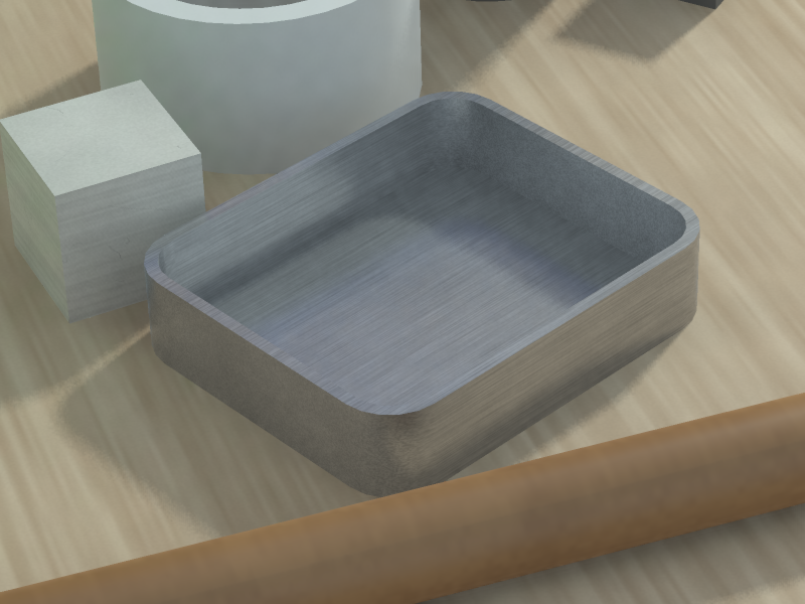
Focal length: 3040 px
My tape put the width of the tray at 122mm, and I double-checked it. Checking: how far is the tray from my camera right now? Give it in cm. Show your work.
True size = 12.2 cm (given)
Endpoints: (222, 402), (637, 178)
Apparent size = √((637 − 222)² + (402 − 178)²) = 472 px
Depth = focal length × true size / apparent size = 3040 × 12.2 / 472 = 78.6 cm
